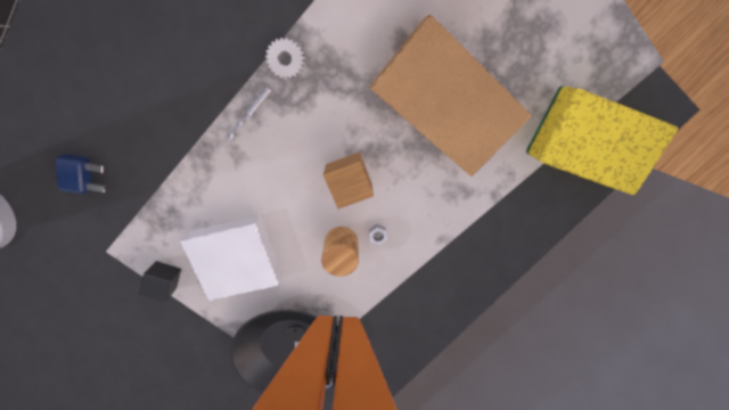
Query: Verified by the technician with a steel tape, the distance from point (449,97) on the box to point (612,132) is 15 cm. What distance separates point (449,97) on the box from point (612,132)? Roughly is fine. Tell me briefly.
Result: 15 cm
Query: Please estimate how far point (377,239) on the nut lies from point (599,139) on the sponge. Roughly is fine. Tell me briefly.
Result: Straight line: 23 cm.
